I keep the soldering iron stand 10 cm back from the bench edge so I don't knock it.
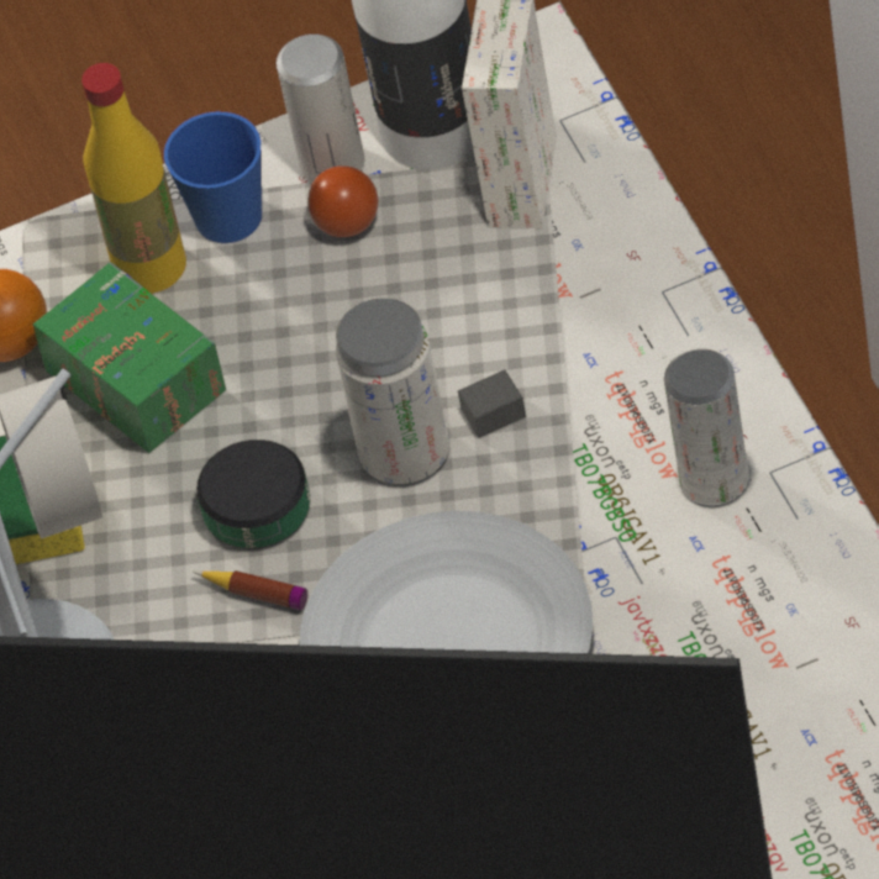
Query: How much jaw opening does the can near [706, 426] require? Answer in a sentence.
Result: Measured across, the can near [706, 426] comes to 5 cm.
